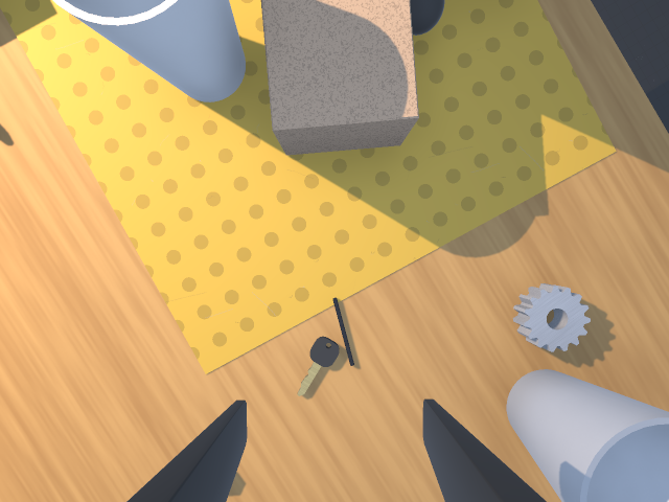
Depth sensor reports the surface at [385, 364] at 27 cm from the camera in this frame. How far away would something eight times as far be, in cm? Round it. Going by the figure you gave, it's 216 cm.
